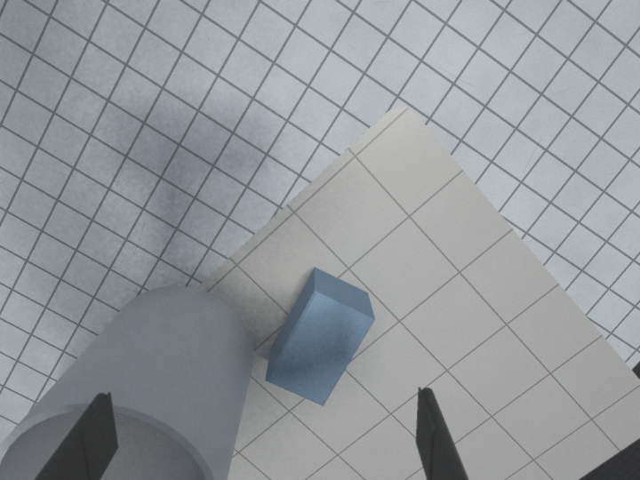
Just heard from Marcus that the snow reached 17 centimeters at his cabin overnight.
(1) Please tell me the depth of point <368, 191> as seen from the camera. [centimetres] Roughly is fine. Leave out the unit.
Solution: 27
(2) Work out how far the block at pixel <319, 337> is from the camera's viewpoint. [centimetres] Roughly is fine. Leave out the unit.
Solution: 25
